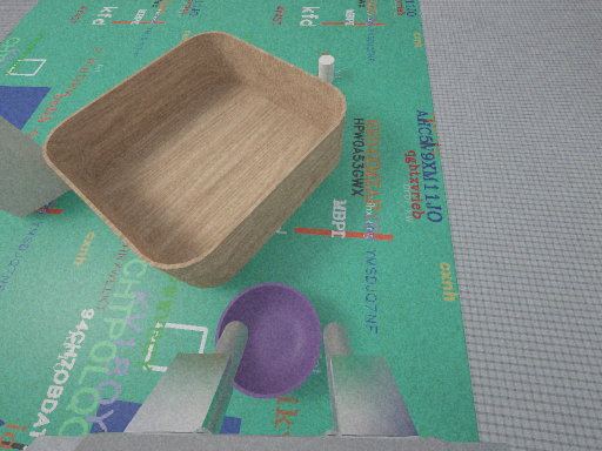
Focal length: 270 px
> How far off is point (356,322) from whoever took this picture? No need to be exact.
It's about 25 cm away.
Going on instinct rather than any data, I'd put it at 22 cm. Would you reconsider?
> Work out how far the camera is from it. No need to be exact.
Roughly 25 cm from the viewpoint.
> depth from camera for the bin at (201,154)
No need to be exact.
34 cm from the camera.
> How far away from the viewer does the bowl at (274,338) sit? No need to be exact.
About 24 cm from the camera.
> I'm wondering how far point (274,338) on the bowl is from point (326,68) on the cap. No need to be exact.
That's roughly 35 cm.
